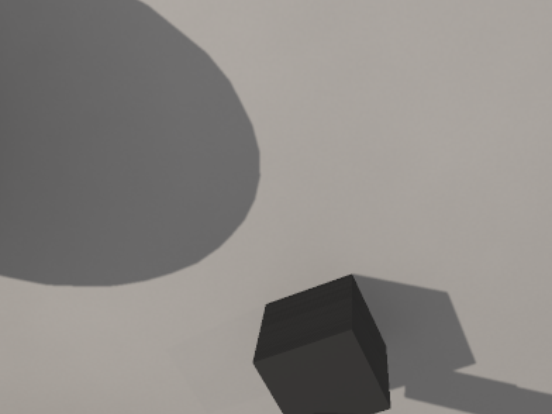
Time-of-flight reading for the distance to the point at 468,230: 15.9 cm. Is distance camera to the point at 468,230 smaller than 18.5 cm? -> Yes.
